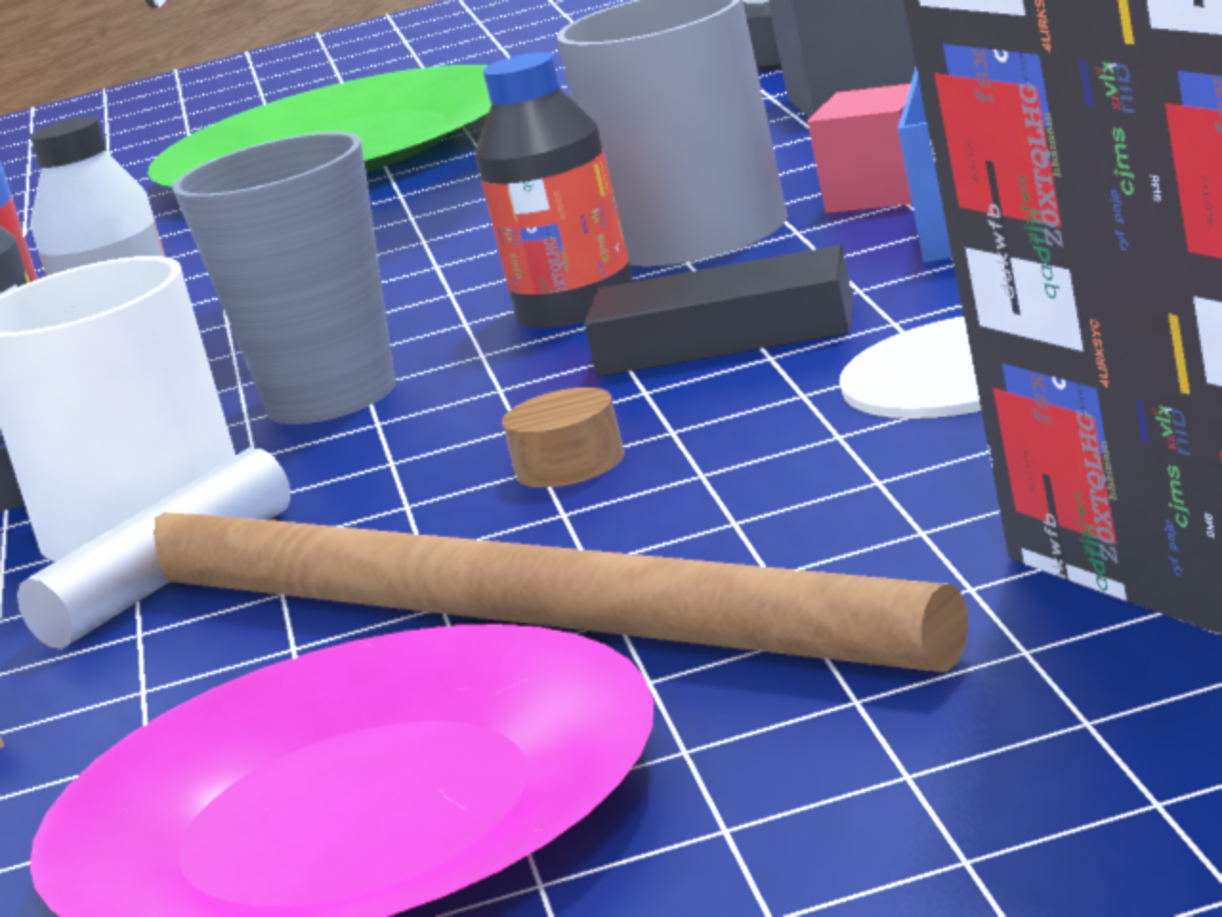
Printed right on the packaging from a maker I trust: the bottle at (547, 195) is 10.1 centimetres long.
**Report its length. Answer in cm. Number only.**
10.1

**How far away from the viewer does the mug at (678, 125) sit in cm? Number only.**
105.5

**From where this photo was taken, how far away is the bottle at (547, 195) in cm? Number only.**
101.6

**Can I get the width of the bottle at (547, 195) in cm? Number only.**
4.7

